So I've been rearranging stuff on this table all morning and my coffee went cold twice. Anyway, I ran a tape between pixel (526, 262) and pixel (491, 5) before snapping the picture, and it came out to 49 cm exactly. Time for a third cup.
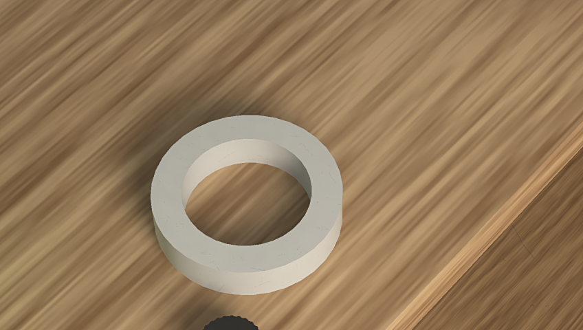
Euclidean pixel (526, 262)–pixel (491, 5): 49 cm.
